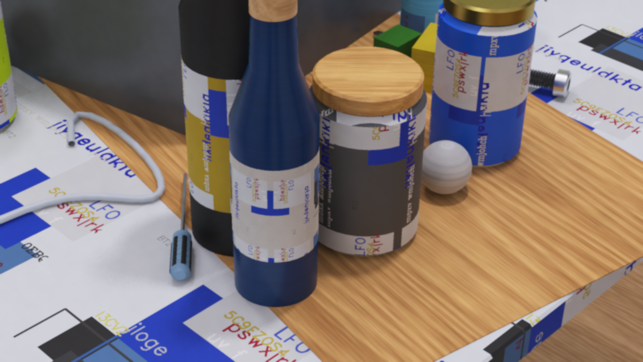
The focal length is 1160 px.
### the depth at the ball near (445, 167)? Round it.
90 cm.

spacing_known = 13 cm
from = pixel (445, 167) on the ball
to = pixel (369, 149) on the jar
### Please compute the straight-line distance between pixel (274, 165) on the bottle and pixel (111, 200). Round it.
23 cm.

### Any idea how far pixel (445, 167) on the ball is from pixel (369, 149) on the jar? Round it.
13 cm.

